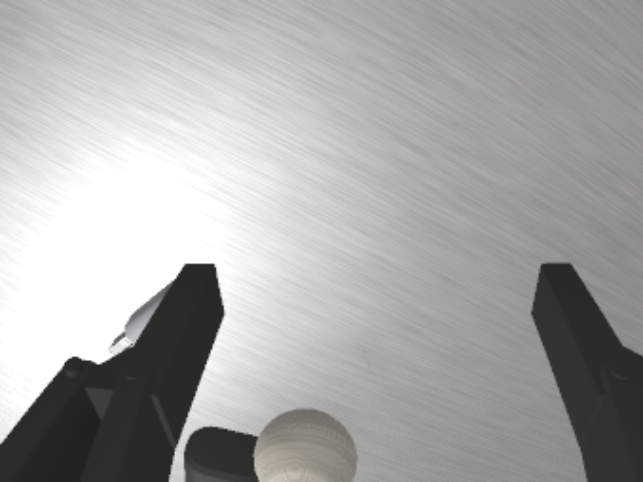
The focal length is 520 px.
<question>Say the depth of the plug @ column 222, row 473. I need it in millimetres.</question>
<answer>176</answer>
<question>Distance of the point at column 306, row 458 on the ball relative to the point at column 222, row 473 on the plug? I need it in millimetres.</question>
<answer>40</answer>
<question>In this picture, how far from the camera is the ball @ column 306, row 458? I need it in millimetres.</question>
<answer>157</answer>
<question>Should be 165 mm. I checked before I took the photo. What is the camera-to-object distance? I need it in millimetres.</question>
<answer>165</answer>
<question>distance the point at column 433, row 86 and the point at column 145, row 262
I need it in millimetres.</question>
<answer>109</answer>
